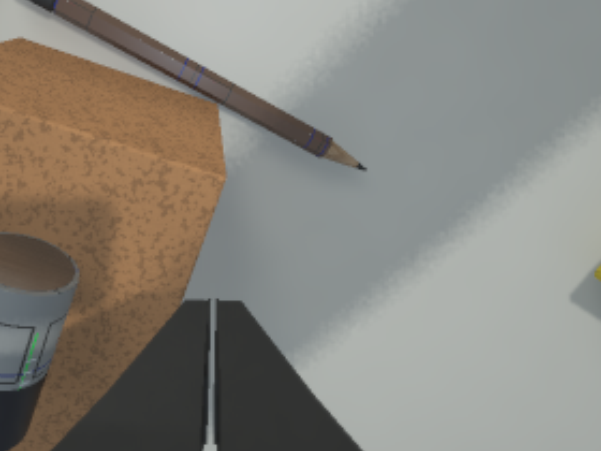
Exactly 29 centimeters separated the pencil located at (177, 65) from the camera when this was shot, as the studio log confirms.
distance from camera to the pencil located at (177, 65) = 29 centimeters
